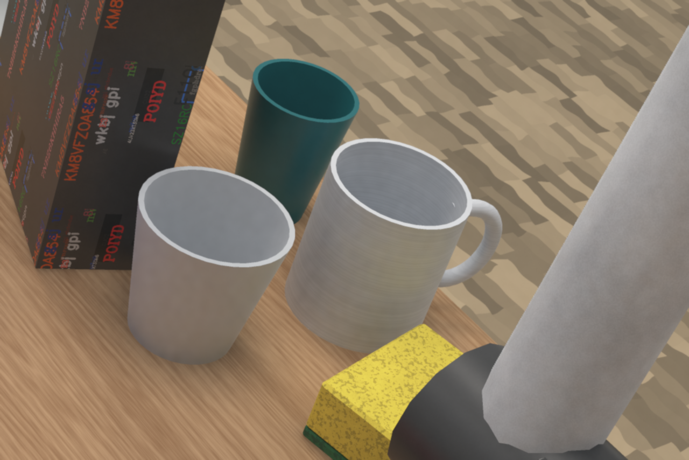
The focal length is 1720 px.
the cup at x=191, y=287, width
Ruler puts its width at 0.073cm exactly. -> I think there's been a mix-up: it looks like 7.5cm, not 0.073cm.
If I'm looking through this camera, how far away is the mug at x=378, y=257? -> 93.3cm
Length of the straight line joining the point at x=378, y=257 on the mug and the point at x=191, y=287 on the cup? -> 11.3cm
